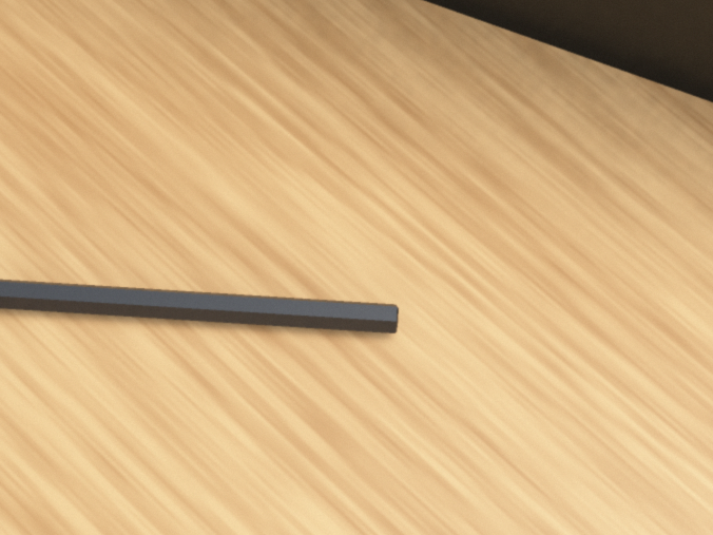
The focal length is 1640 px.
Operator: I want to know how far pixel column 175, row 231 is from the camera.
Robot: 0.244 meters.
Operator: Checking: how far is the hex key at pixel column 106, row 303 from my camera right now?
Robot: 0.235 meters.
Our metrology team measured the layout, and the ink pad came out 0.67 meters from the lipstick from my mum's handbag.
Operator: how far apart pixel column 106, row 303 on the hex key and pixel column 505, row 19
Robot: 0.078 meters.
